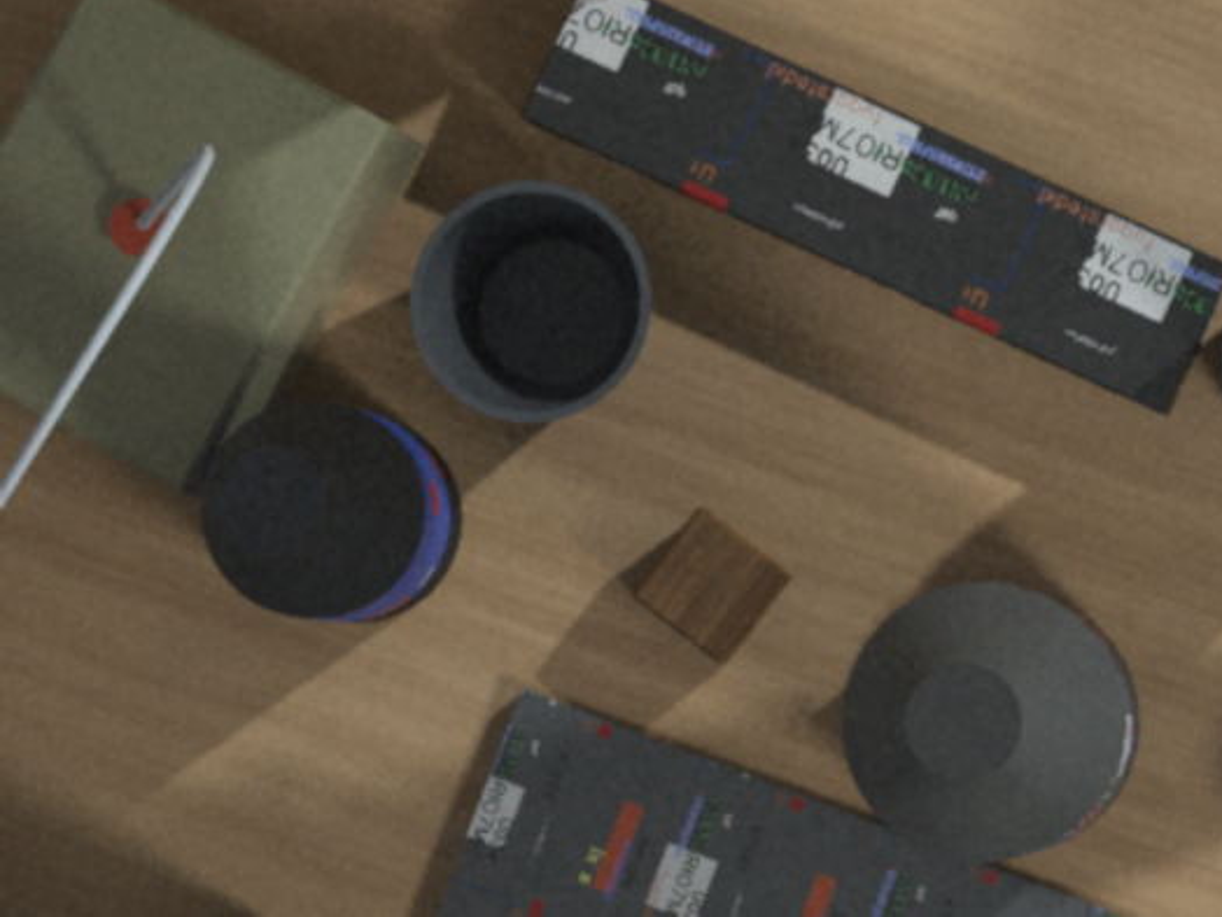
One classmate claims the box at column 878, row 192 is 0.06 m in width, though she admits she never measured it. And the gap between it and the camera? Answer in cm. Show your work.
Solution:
Actual size ≈ 4.7 cm
Edges: (844, 266), (912, 118)
Size in pixels = √((912 − 844)² + (266 − 118)²) = 163 px
Focal length ≈ 10670 px
Depth = focal length × actual size / size in pixels = 10670 × 4.7 / 163 = 307.7 cm
